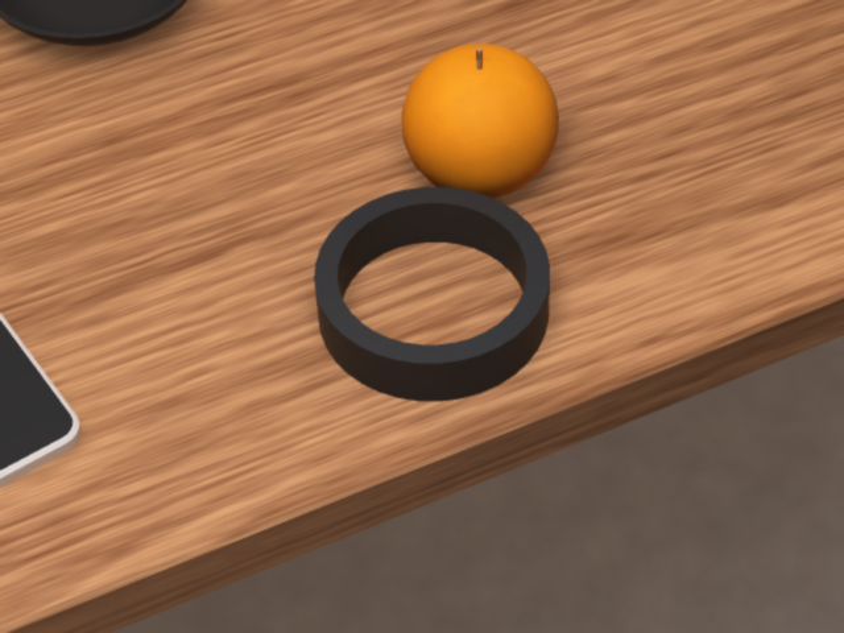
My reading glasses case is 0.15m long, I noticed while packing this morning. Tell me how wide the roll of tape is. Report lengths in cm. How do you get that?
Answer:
Depth: about 79.3 cm
Edge pixels: (315, 294), (549, 294)
Apparent span = 549 - 315 = 234 px
Focal length: about 2000 px
Real span = depth * apparent span / focal length = 79.3 * 234 / 2000 = 9.3 cm
